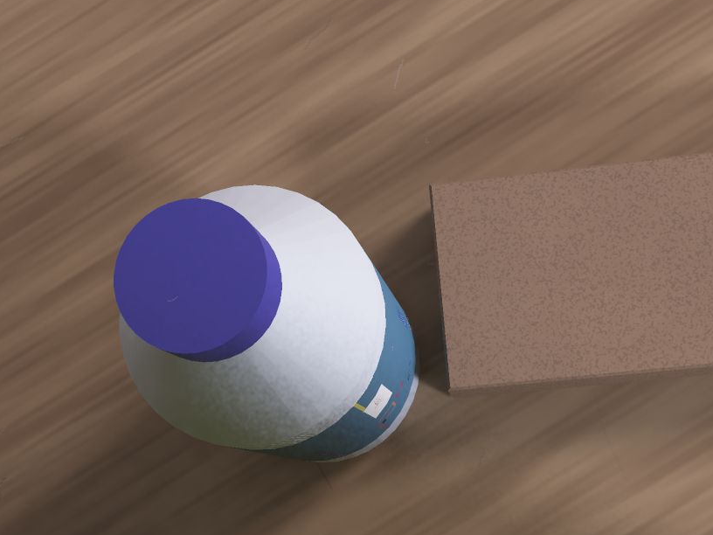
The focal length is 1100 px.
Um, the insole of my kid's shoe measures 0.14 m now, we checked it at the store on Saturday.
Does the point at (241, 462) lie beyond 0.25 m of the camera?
yes
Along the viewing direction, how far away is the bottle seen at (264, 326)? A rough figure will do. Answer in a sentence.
The camera is 0.22 m from the bottle seen at (264, 326).
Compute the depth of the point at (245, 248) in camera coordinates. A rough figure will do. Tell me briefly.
Depth: 0.21 m.
